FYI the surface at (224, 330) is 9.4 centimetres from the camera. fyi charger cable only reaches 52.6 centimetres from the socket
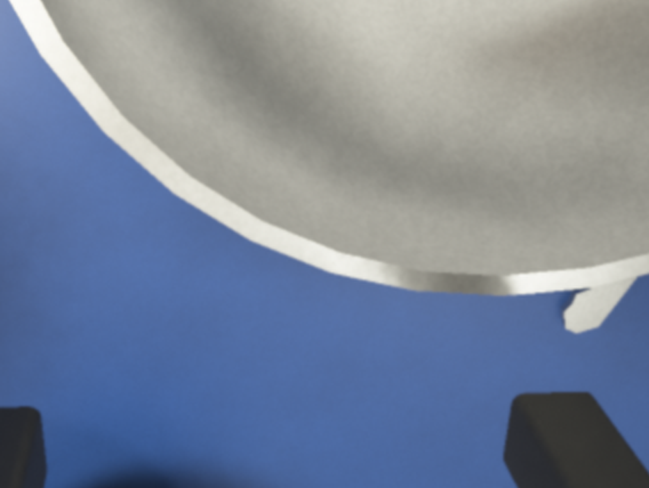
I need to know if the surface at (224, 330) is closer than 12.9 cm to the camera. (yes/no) Yes.
